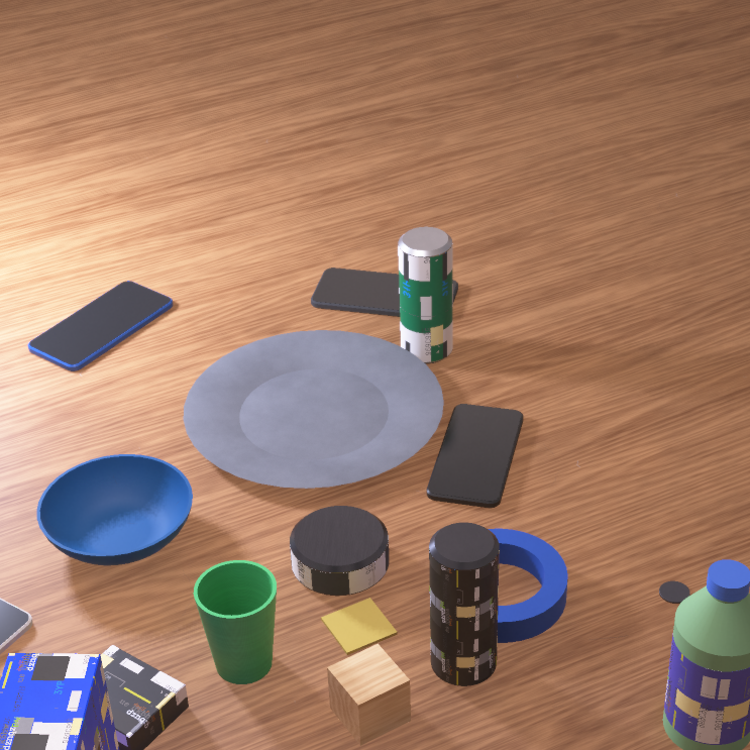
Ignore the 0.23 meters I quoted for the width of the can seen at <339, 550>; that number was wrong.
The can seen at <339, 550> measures 0.08 meters across.
